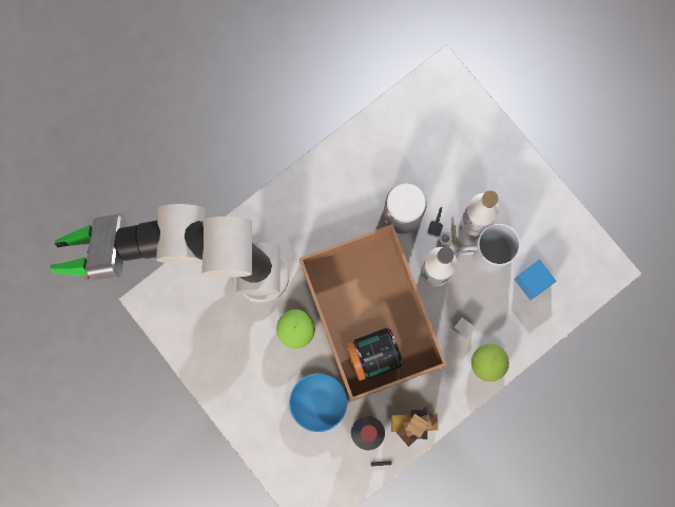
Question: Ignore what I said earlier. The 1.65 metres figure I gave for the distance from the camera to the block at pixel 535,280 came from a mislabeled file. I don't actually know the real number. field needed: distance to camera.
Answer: about 2.13 metres

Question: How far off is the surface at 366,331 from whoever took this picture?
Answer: about 2.17 metres

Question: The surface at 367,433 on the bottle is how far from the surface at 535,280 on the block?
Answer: about 0.48 metres

